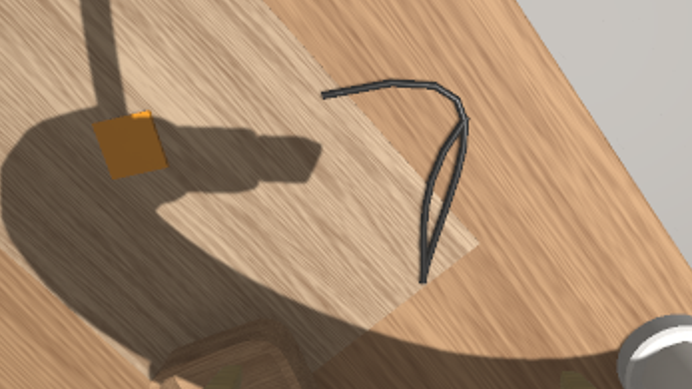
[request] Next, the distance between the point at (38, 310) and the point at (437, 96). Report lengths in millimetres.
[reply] approx. 377 millimeters
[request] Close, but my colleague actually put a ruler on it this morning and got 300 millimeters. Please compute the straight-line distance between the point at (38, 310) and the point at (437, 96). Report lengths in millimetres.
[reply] 300 millimeters
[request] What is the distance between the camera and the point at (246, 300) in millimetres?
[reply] approx. 387 millimeters
